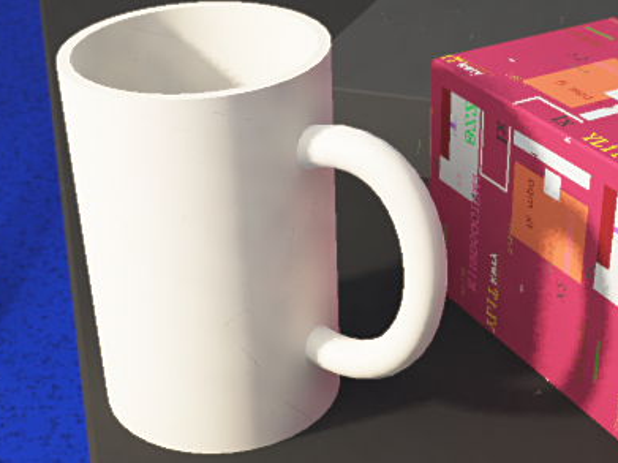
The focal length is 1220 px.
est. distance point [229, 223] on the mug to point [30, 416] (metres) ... 1.44
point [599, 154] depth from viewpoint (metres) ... 0.295
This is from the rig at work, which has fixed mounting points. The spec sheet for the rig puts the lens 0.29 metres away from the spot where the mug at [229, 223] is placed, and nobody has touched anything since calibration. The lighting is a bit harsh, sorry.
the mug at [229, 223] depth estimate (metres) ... 0.29
